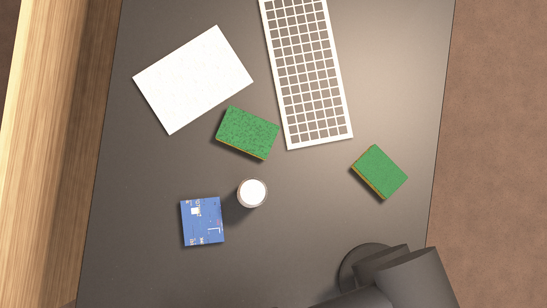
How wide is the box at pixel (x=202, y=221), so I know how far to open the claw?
0.07 m

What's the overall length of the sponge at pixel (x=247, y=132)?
0.11 m

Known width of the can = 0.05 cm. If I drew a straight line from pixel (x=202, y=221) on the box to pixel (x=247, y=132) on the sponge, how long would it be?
0.19 m

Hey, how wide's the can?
It looks closer to 0.05 m, so I'd double-check that 0.05 cm.

